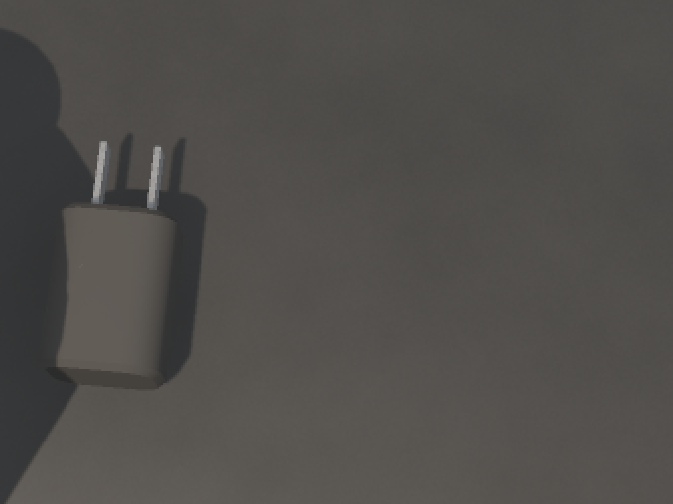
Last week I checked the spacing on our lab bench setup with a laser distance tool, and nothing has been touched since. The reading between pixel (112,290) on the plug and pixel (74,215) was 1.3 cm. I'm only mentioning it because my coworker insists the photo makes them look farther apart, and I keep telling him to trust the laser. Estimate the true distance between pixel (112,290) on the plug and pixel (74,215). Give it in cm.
It's 1.3 cm, as stated.

